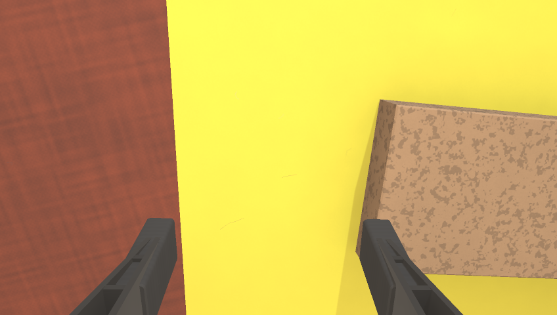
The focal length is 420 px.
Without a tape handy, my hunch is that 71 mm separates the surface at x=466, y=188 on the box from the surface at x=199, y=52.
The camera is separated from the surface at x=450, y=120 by 200 mm.
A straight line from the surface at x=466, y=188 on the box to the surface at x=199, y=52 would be 148 mm long.
